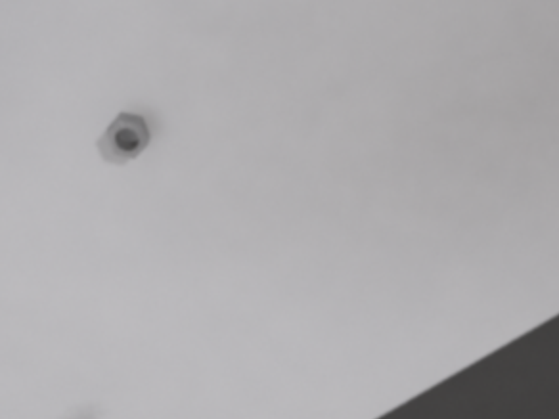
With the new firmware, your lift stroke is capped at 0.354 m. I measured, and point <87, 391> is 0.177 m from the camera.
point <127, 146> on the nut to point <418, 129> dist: 0.058 m
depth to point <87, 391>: 0.177 m
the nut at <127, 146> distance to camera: 0.137 m
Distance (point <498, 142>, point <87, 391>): 0.119 m
